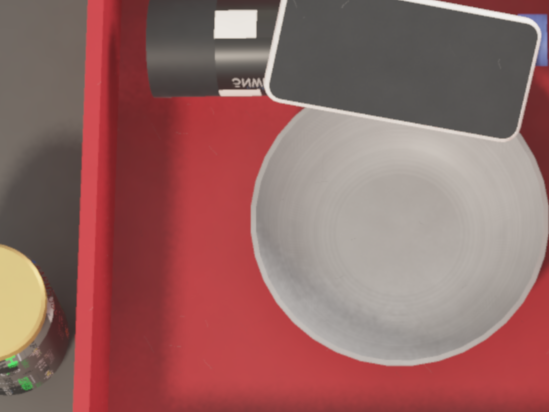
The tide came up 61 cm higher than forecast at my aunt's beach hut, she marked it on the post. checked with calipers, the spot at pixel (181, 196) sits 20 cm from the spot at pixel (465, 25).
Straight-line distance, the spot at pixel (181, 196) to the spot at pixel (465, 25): 20 cm.
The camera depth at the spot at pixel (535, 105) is 181 cm.
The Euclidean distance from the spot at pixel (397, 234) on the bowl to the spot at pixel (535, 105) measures 11 cm.
